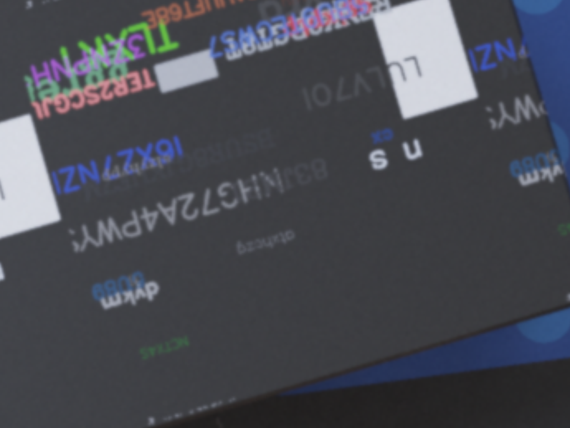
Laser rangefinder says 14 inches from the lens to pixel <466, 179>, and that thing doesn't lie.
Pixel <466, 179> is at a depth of 14 inches.
